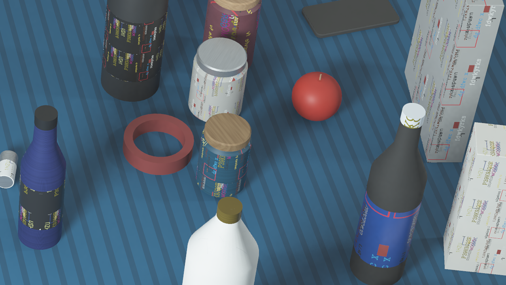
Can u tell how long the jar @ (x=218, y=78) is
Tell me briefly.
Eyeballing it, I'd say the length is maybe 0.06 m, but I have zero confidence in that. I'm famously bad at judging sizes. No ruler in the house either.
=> Probably 0.11 m.
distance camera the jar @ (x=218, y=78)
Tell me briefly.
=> The camera is 2.78 m from the jar @ (x=218, y=78).
